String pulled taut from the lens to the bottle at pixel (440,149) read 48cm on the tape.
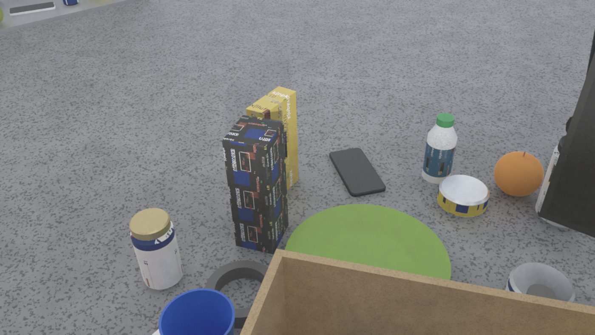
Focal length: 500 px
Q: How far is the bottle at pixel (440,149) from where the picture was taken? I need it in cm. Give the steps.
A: Depth ≈ 48.0 cm (given)
There's nothing to calculate: the depth is 48.0 cm.
